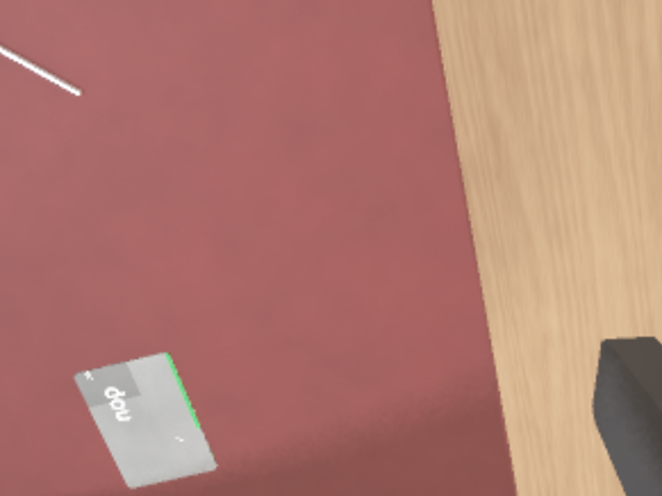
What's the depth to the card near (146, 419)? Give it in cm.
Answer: 48.6
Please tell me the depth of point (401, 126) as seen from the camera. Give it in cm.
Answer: 40.5
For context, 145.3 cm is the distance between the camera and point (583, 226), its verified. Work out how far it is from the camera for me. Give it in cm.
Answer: 145.3
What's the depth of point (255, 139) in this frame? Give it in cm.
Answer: 40.4
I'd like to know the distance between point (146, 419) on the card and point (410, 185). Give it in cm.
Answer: 19.8
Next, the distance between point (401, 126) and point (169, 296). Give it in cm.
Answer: 14.7
